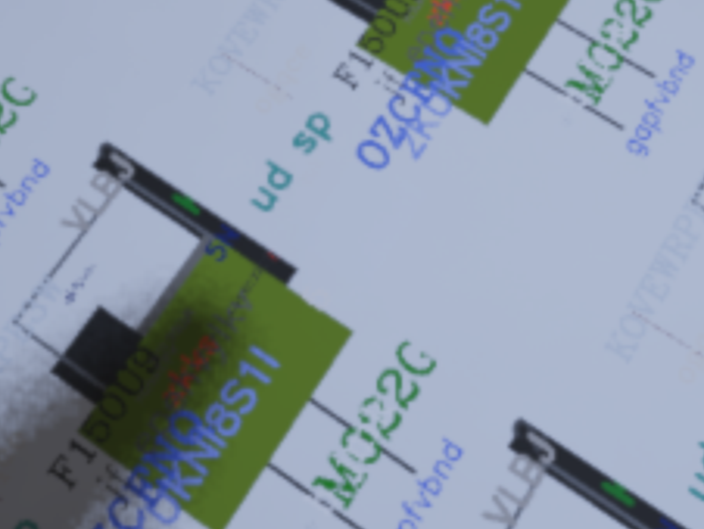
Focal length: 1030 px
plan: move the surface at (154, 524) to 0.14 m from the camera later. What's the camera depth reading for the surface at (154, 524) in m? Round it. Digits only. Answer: 0.15
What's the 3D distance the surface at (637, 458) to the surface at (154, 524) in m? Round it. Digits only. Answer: 0.07
